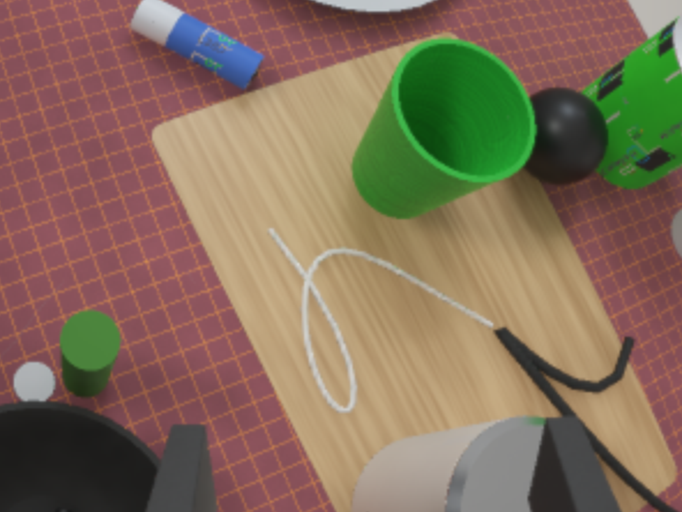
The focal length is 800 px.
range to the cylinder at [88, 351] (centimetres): 27
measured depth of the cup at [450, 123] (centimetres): 42
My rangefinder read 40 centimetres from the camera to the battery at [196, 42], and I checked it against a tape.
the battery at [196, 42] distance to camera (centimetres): 40
